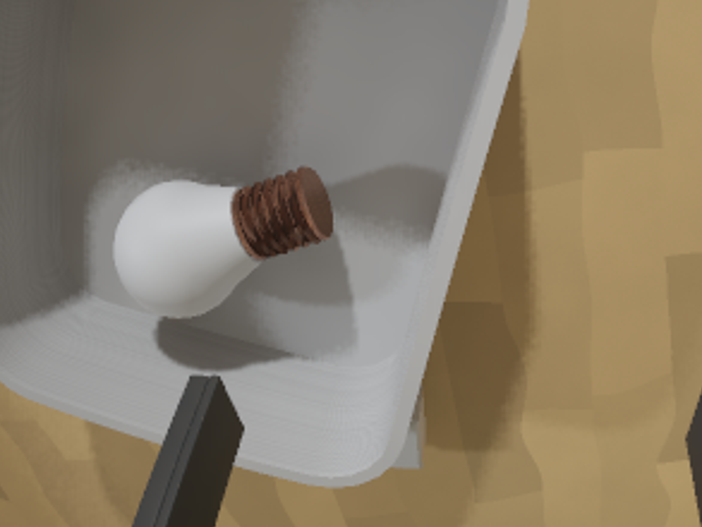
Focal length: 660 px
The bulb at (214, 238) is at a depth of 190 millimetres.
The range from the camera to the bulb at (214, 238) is 190 millimetres.
